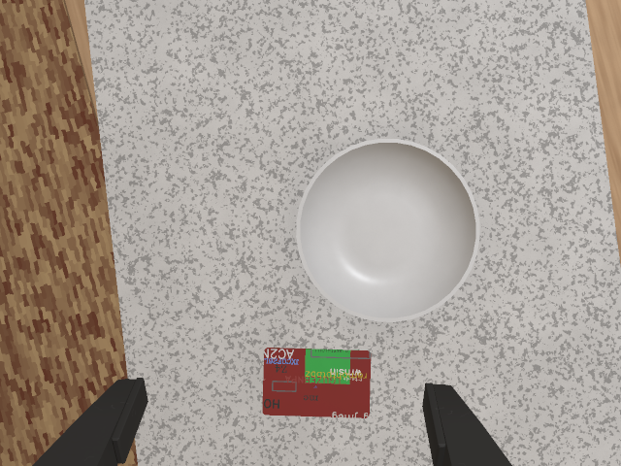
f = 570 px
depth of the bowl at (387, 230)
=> Roughly 45.5 cm.
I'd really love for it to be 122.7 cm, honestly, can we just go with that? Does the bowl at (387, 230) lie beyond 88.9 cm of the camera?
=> Nope.
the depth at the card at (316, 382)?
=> Roughly 45.7 cm.
